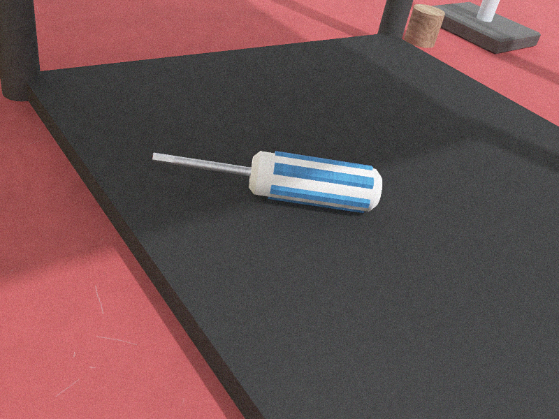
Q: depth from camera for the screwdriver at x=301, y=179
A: It's 26 centimeters away.
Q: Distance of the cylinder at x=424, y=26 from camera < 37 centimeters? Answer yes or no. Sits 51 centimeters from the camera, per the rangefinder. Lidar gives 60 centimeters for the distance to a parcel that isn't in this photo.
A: No.
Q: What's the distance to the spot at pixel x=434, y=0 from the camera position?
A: 66 centimeters from the camera.
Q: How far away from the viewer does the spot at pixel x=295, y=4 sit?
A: Depth: 56 centimeters.
